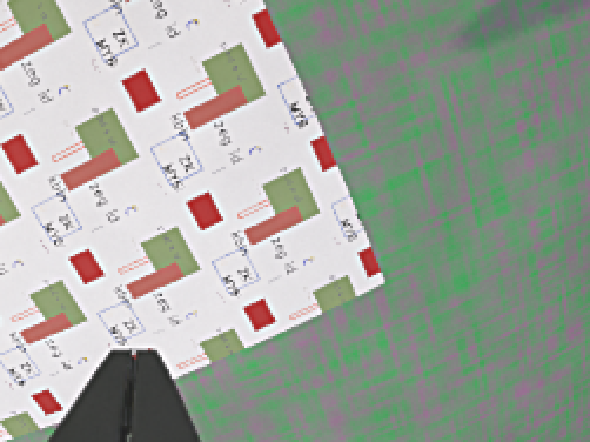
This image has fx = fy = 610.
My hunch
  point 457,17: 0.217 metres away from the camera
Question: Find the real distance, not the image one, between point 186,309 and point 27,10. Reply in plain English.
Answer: Around 0.143 metres, point to point.

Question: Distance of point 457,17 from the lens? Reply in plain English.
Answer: Roughly 0.239 metres from the viewpoint.

